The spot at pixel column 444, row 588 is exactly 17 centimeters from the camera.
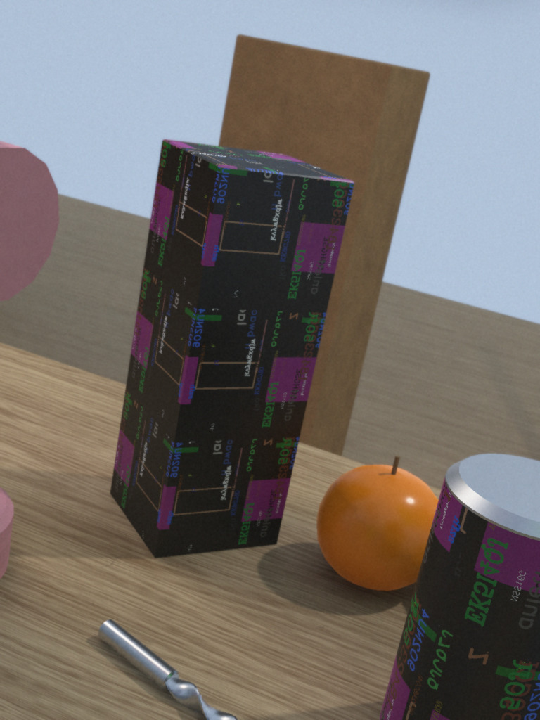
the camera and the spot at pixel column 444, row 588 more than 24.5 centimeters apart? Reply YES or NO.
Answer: NO.
